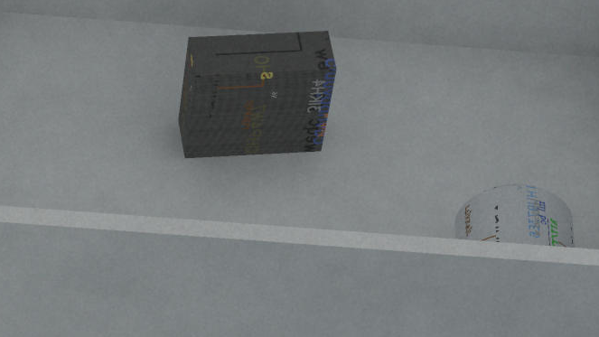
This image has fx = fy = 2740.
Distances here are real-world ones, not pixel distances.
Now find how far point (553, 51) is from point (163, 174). 0.8 ft
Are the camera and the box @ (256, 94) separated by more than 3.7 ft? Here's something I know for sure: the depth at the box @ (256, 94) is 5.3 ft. Yep
